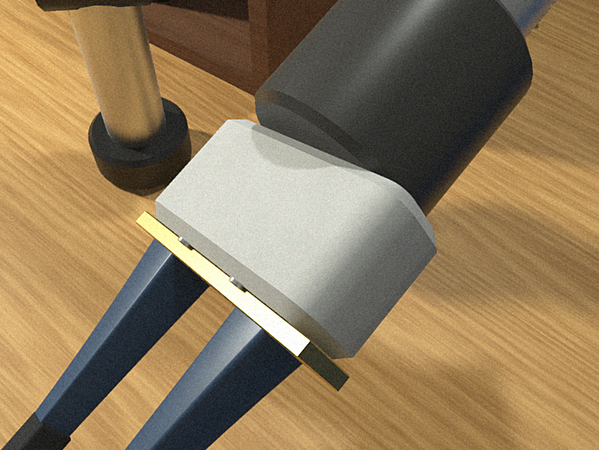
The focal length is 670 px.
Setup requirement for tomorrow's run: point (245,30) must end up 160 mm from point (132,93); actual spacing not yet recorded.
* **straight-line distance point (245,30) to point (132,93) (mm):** 188
